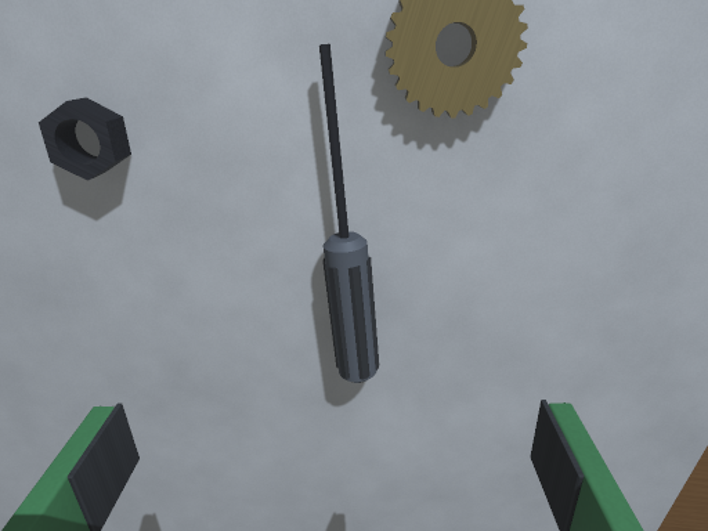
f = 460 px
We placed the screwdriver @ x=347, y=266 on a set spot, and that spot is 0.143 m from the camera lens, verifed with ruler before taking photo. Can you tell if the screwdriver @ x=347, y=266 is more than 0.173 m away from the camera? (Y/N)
N
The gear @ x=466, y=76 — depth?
It's 0.126 m away.
